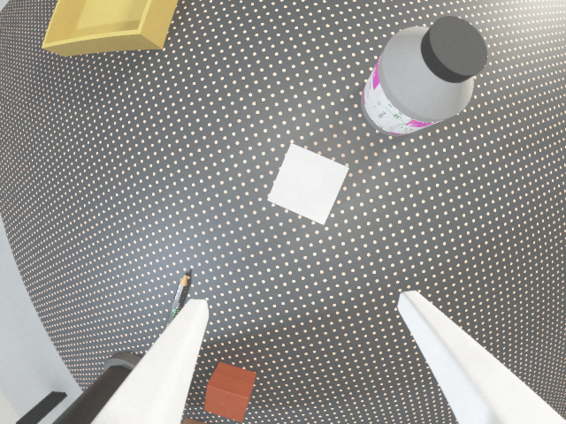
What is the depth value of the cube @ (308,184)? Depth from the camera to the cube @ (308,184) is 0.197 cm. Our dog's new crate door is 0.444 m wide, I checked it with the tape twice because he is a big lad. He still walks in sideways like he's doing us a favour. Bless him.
0.197 cm can't be right. It looks like about 0.197 m.
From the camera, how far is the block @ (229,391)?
0.236 m
